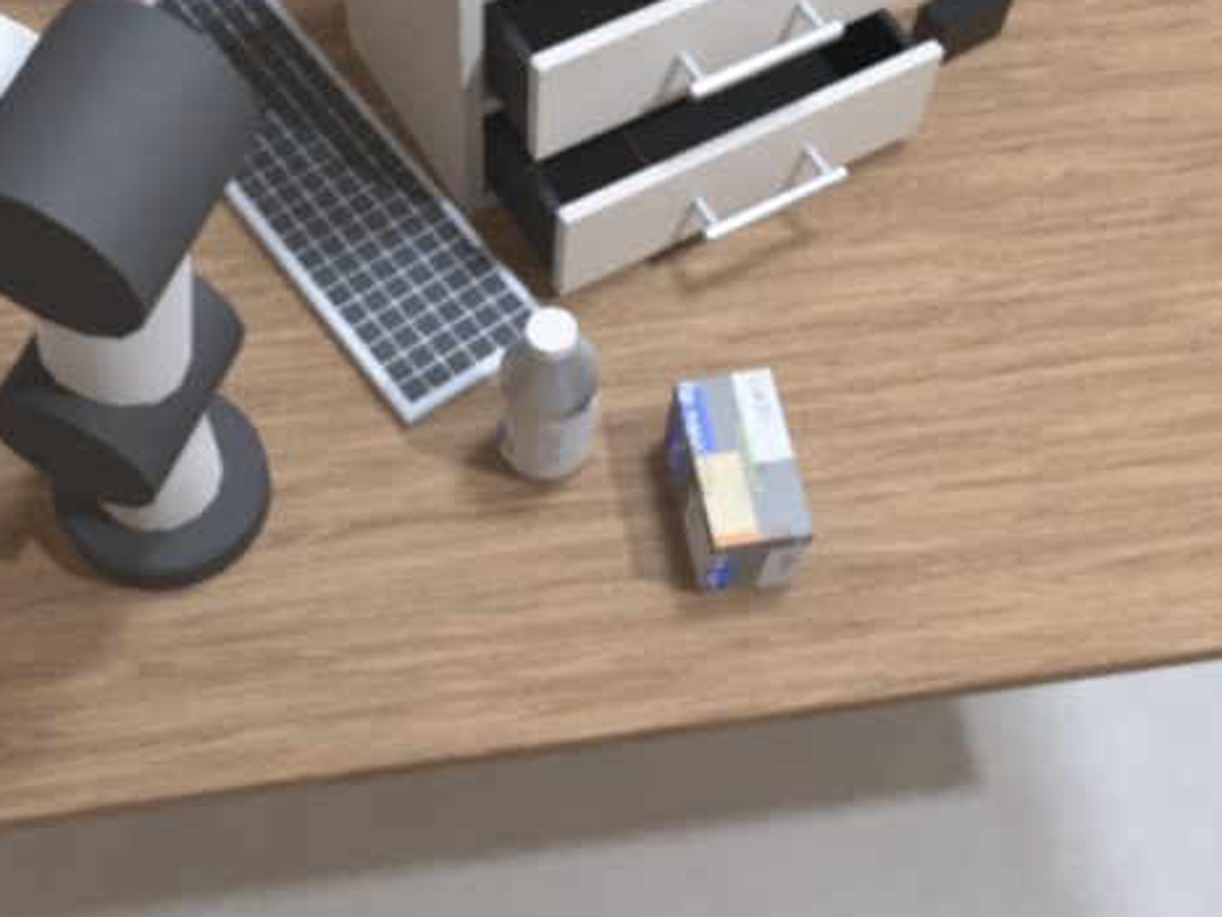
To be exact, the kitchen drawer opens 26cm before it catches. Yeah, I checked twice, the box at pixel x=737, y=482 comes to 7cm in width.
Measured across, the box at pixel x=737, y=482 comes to 7cm.
